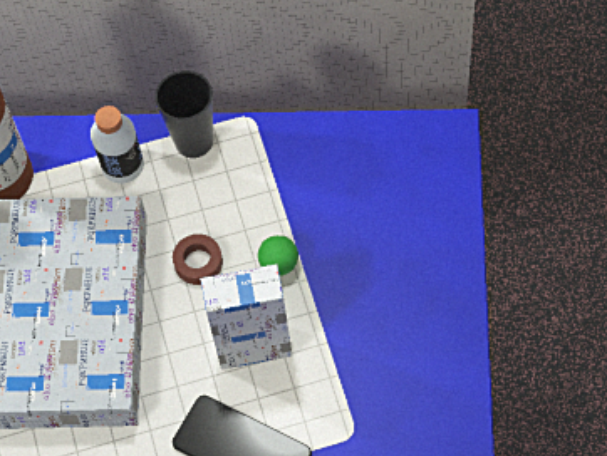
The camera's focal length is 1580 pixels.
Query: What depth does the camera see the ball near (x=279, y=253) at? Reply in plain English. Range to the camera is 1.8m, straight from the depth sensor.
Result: 1.8m from the camera.
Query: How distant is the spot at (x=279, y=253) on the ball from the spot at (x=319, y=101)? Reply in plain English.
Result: Straight line: 0.62m.
